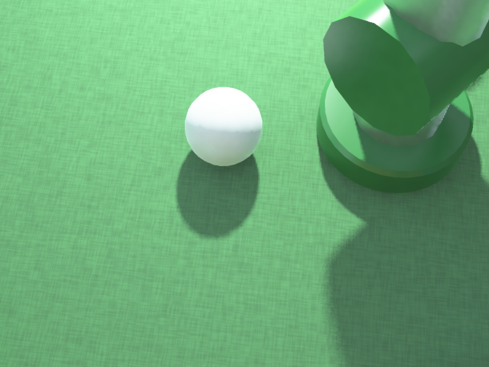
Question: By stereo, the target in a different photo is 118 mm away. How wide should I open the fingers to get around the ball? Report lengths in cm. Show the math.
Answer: Distance from the camera ≈ 59.7 cm
Opposite edges: (185, 126), (262, 126)
Size in the image = 262 - 185 = 77 px
Focal length ≈ 710 px
True size = distance from the camera * size in the image / focal length = 59.7 * 77 / 710 = 6.5 cm
